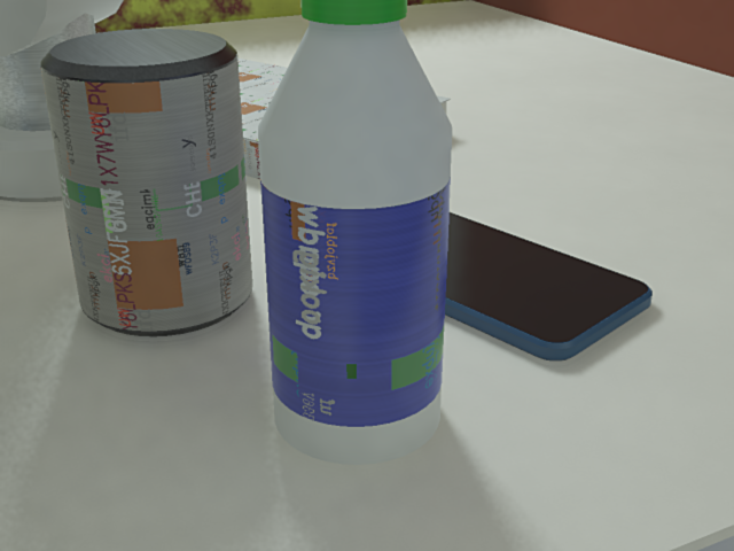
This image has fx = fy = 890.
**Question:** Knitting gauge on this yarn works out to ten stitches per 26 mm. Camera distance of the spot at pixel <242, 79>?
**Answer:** 642 mm.

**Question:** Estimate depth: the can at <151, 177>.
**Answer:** 328 mm.

